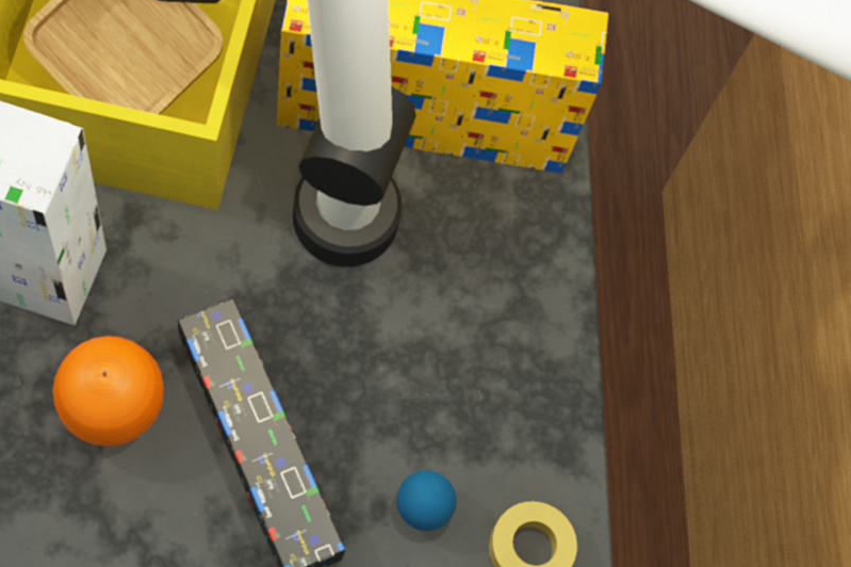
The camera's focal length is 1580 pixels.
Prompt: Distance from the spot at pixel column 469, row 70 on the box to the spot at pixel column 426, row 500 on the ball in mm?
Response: 306mm

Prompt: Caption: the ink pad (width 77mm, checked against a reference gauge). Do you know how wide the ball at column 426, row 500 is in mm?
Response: 42mm

